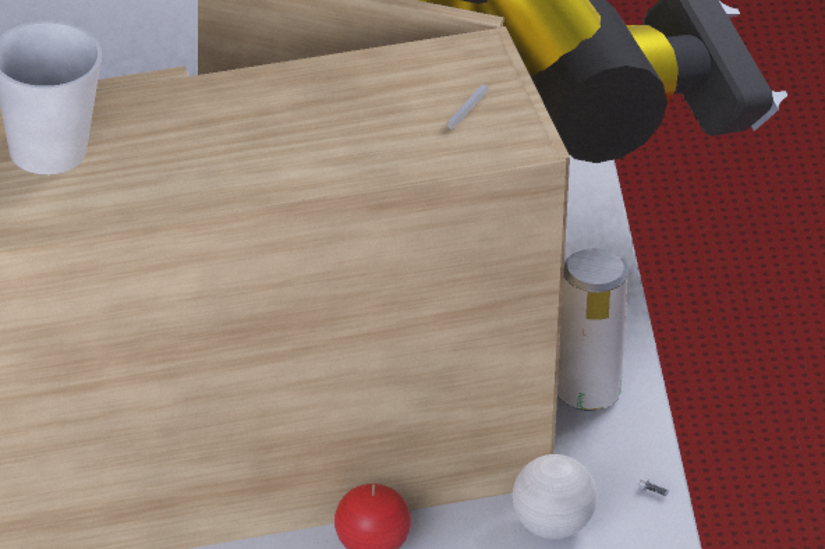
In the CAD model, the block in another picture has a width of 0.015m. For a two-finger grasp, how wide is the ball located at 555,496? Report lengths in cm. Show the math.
Depth ≈ 439.8 cm
Edge pixels: (513, 496), (597, 496)
Size in pixels = 597 - 513 = 84 px
Focal length ≈ 5610 px
Actual size = depth · size in pixels / focal length = 439.8 · 84 / 5610 = 6.6 cm
